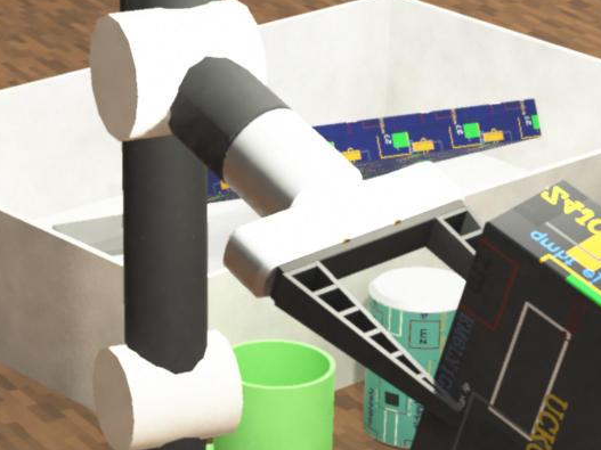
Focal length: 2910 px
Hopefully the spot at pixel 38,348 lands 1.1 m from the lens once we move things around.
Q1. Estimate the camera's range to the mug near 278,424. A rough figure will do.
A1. Close to 1.9 m.

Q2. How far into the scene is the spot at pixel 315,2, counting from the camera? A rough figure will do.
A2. About 3 m from the camera.

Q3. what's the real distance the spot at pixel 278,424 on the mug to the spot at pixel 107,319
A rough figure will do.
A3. I get 0.2 m.

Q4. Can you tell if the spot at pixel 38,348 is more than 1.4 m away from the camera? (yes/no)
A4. Yes

